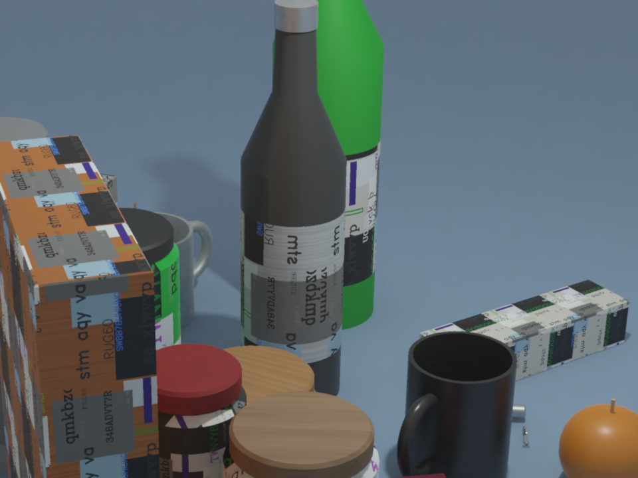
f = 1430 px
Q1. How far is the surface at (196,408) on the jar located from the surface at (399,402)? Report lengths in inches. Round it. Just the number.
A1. 12

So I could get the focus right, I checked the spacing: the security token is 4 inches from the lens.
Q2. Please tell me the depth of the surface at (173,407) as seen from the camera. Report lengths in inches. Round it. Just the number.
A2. 31

